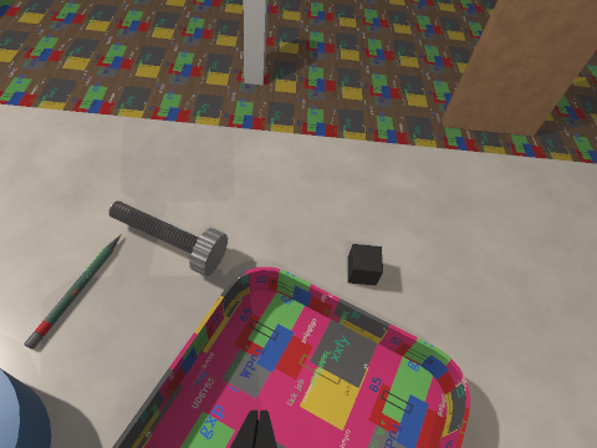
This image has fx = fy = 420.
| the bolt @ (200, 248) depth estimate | 33.7 cm |
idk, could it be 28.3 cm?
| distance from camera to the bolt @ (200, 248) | 33.7 cm |
